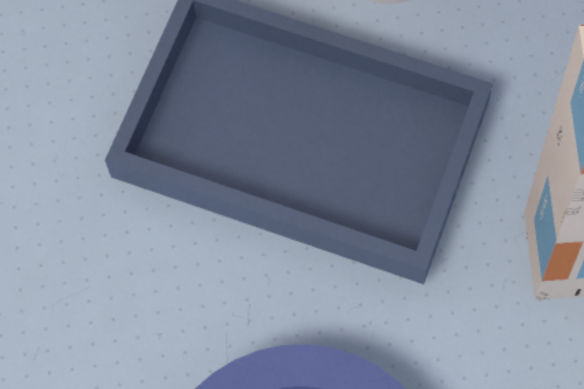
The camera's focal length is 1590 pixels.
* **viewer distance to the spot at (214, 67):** 67cm.
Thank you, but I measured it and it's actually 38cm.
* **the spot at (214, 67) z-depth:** 38cm.
